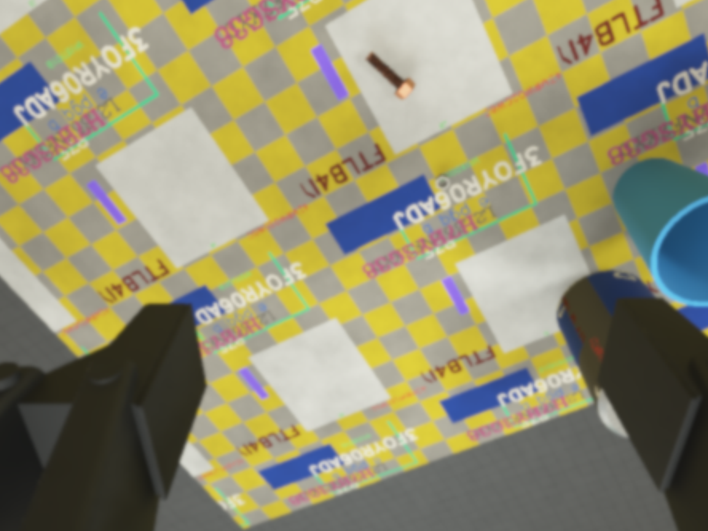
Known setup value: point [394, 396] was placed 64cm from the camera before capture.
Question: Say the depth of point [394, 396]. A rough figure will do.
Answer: 64cm from the camera.

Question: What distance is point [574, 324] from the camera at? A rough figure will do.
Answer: The depth is 52cm.

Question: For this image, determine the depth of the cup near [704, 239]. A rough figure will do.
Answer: The camera is 47cm from the cup near [704, 239].

